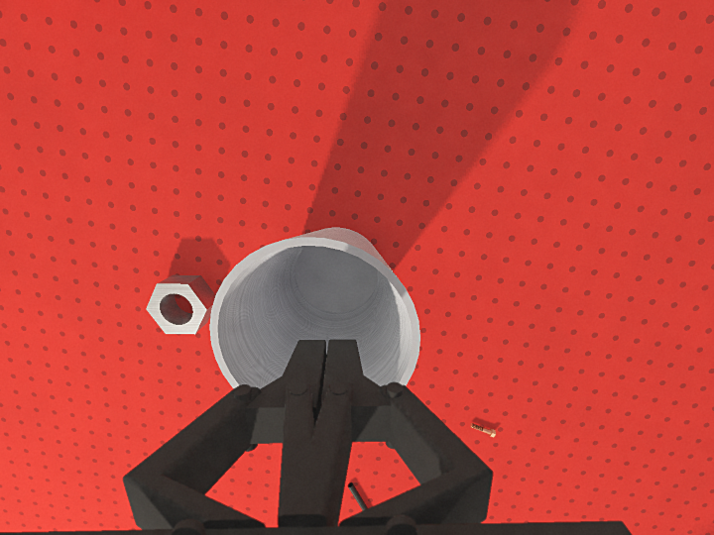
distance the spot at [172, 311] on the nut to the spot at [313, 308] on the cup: 9cm
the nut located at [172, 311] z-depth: 22cm
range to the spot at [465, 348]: 23cm
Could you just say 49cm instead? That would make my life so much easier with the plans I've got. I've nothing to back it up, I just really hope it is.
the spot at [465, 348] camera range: 23cm
